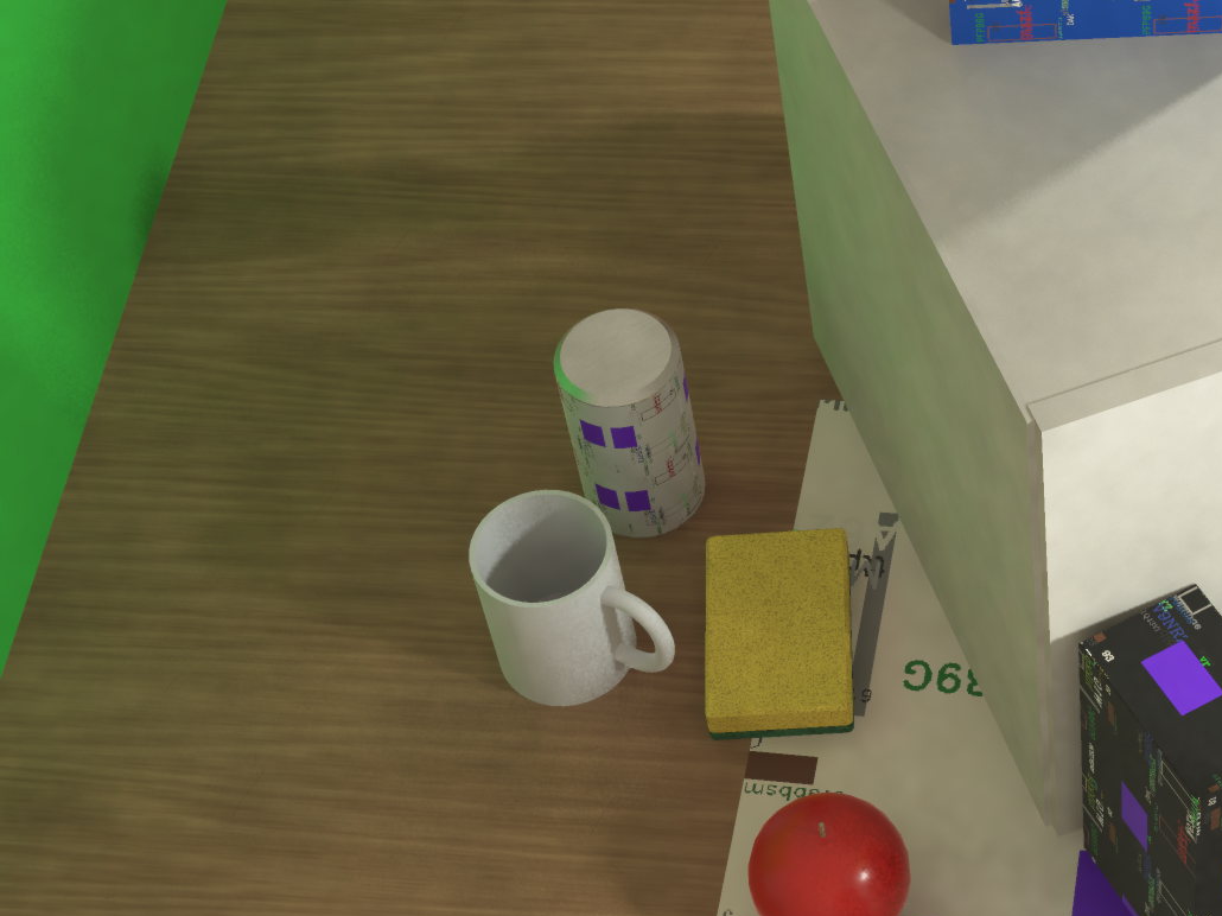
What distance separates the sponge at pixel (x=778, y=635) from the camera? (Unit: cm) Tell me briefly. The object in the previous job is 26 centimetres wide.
Roughly 155 centimetres.
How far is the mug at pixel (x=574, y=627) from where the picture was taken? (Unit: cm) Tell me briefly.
It's about 152 centimetres away.
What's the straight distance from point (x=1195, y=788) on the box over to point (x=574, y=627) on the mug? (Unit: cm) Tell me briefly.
Roughly 36 centimetres.
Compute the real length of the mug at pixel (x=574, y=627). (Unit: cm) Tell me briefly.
around 11 centimetres
